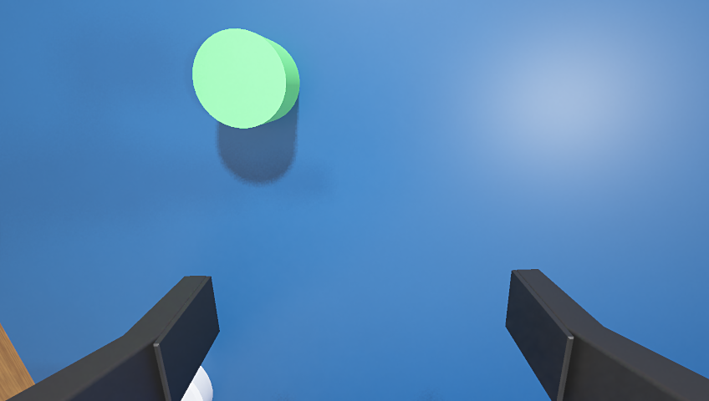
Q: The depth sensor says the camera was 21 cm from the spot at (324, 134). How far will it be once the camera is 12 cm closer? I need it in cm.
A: 9
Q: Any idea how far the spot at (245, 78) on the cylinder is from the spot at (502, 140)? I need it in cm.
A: 14
